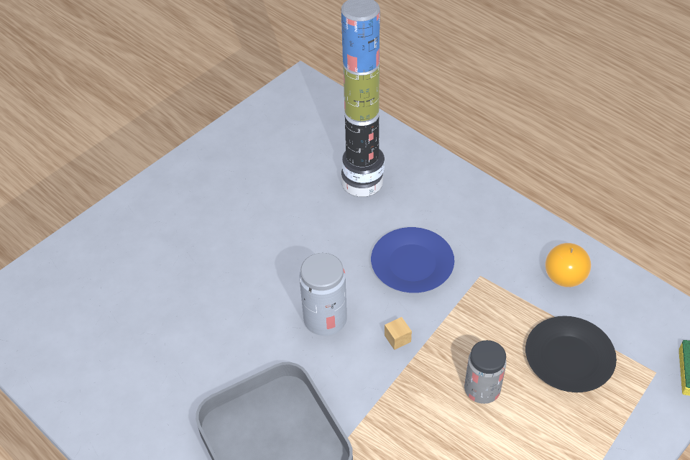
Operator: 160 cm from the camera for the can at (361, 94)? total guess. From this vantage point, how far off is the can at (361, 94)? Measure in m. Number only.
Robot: 1.69
